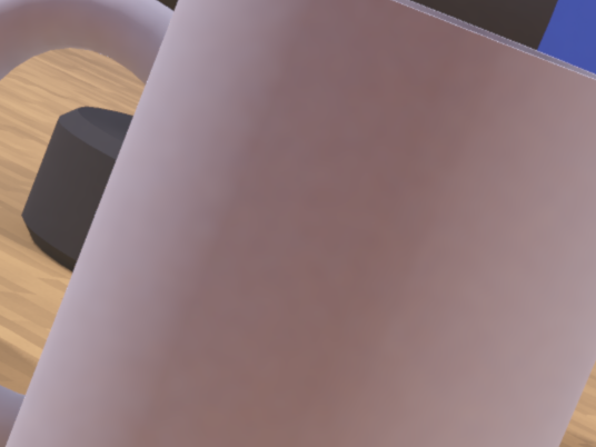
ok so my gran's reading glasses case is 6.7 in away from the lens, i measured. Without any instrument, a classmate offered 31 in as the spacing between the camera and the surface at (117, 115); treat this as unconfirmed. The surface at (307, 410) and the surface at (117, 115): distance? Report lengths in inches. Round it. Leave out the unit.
15
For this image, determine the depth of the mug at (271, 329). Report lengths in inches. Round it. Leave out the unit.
11
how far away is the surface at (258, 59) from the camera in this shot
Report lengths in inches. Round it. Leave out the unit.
11
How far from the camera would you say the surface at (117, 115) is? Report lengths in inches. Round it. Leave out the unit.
25
